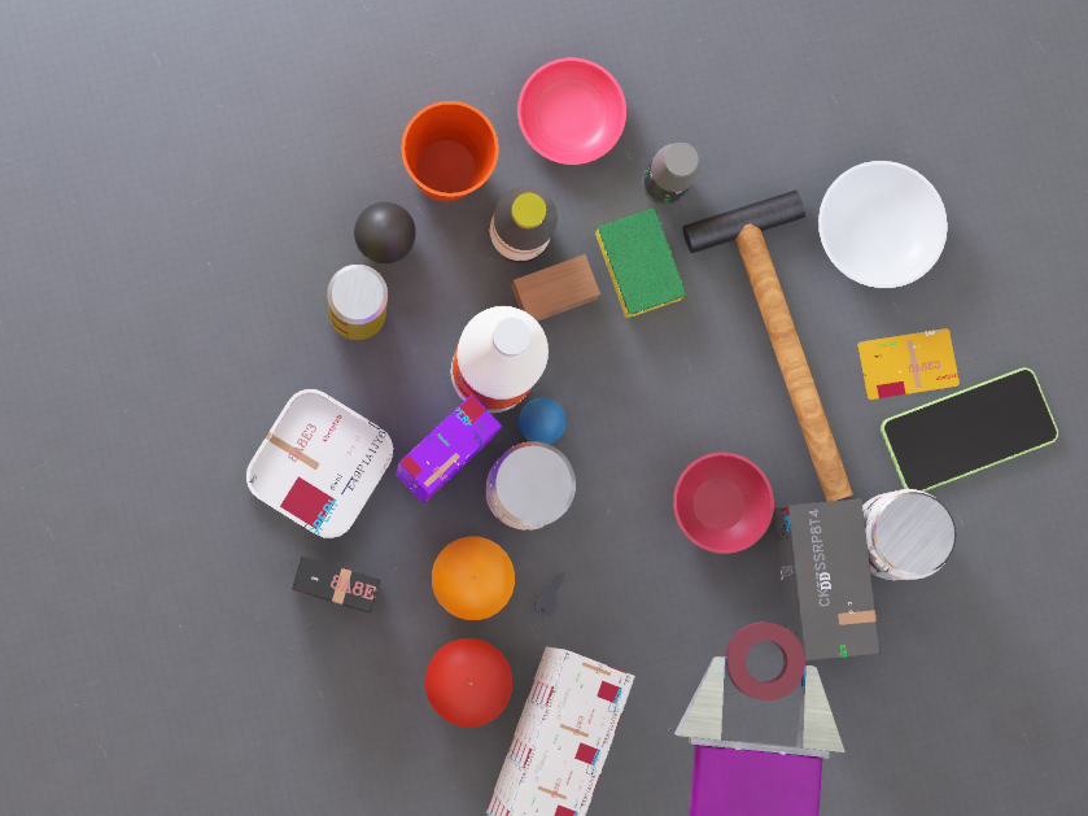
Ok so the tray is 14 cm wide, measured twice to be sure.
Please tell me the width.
14 cm
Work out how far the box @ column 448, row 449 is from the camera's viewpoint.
~275 cm
